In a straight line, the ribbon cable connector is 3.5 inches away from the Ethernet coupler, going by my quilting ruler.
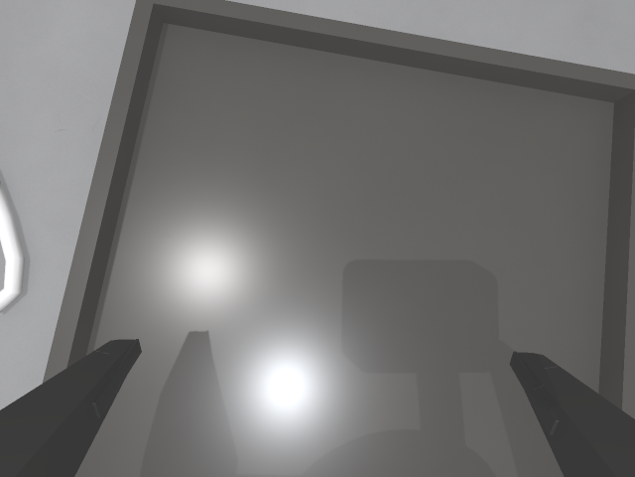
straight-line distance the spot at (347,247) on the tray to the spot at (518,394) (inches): 3.5
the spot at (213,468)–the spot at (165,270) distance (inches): 3
